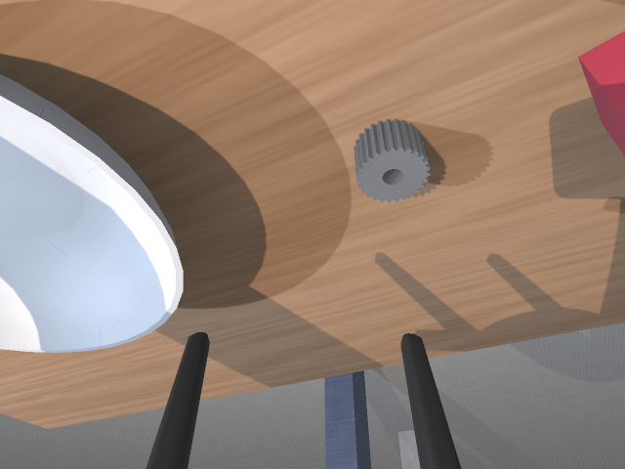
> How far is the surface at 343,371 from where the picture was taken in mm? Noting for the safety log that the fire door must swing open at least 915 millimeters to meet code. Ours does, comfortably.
Roughly 362 millimeters
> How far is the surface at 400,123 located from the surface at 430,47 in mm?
Roughly 31 millimeters
